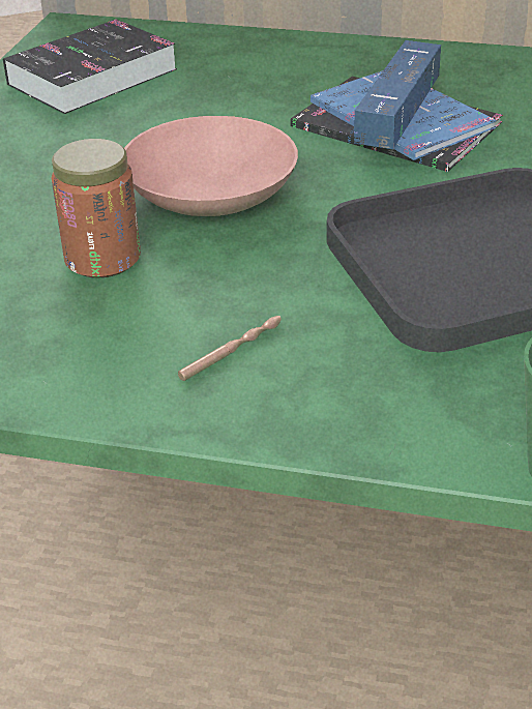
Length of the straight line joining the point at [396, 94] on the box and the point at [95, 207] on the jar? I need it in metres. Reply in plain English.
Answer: Roughly 0.393 m.
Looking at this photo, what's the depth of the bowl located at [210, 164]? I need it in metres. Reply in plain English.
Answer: Its depth is about 1.177 m.
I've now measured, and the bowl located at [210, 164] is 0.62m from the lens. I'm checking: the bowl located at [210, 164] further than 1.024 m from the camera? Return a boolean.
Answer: false
